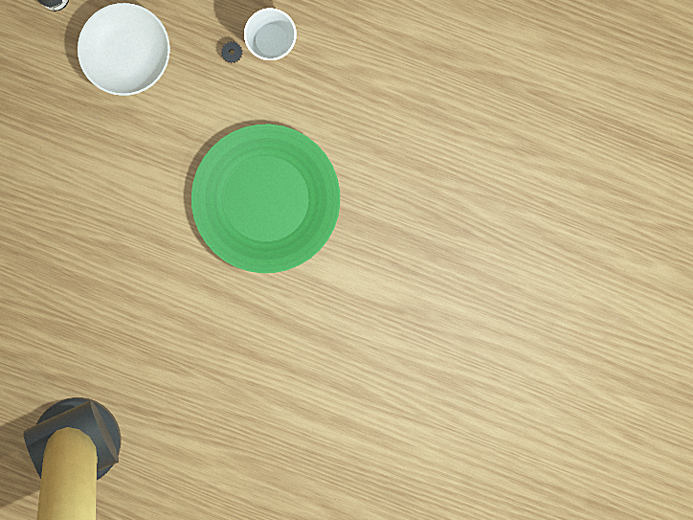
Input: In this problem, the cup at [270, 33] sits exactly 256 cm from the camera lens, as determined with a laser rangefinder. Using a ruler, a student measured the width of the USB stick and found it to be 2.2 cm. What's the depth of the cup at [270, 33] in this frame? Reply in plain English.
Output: It's 256 cm away.
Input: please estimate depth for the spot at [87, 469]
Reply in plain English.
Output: The depth is 233 cm.
